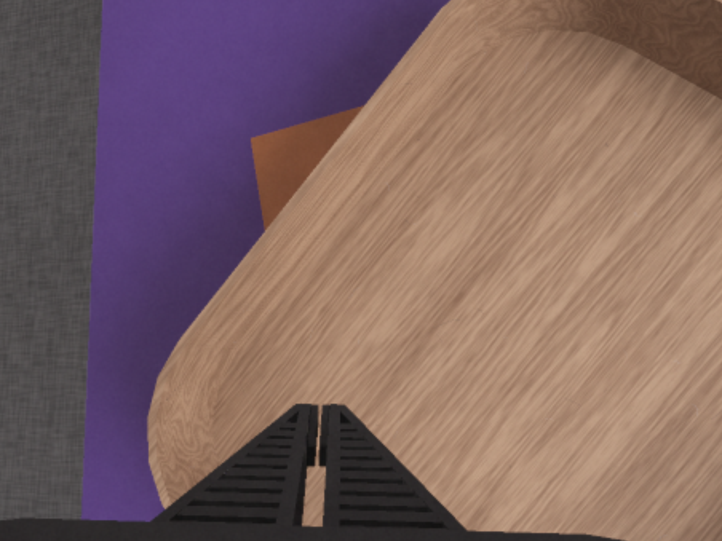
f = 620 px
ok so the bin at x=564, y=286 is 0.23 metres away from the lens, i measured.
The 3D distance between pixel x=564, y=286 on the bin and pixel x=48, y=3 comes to 1.086 metres.
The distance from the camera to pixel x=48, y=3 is 1.019 metres.
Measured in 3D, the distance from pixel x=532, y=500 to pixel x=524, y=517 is 0.007 metres.
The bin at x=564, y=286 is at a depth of 0.23 metres.
